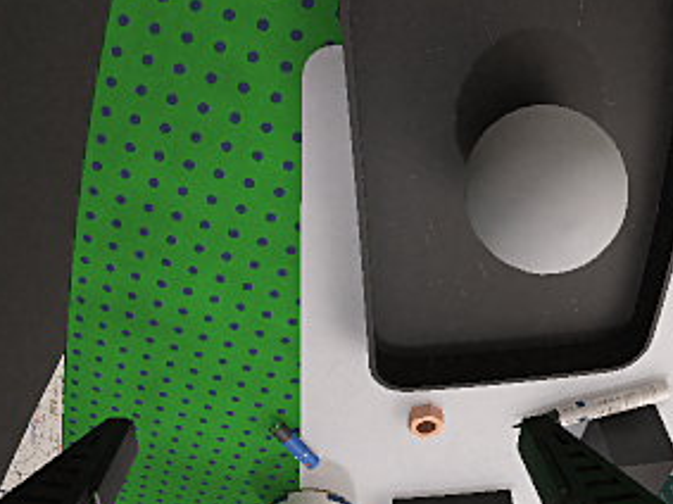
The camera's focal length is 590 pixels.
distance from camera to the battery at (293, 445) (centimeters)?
35.6 cm

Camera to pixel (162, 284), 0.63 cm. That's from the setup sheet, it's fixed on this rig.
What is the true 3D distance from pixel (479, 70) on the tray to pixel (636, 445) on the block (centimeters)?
25.2 cm

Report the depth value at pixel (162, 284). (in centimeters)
About 30.1 cm, going by the photo. Is 0.63 cm a typo?

